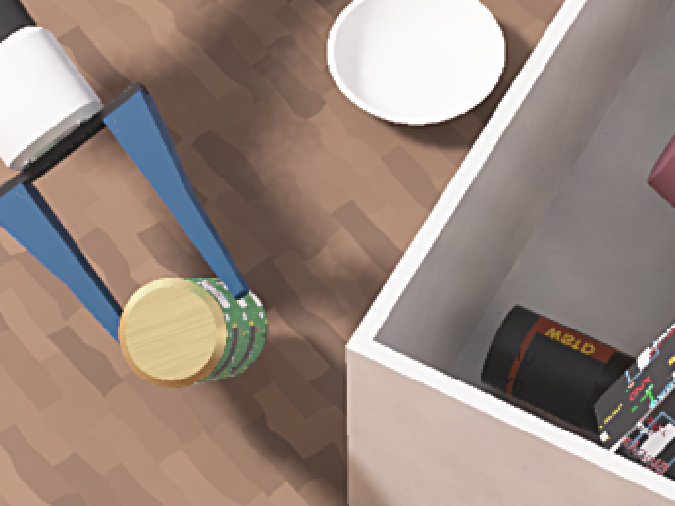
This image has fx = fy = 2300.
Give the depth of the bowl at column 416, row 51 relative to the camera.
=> It's about 1366 mm away.
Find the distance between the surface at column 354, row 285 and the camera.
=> Its depth is about 1283 mm.
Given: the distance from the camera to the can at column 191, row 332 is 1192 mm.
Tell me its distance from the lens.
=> The answer is 1192 mm.
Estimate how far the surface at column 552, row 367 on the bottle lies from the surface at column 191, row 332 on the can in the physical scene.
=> I get 227 mm.
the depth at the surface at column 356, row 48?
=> 1475 mm from the camera.
